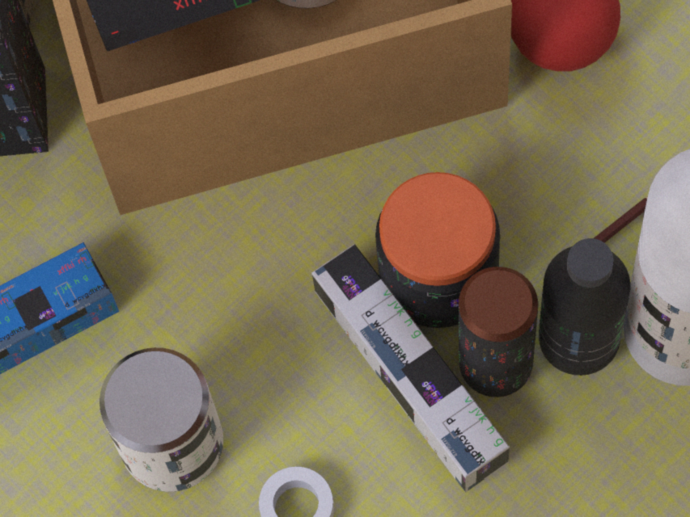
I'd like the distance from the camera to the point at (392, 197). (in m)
1.64
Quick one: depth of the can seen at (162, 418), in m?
1.58
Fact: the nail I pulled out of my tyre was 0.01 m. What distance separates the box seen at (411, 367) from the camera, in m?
1.66
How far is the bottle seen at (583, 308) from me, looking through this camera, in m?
1.58
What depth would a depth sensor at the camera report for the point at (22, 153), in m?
1.77
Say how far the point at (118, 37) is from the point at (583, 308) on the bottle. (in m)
0.37
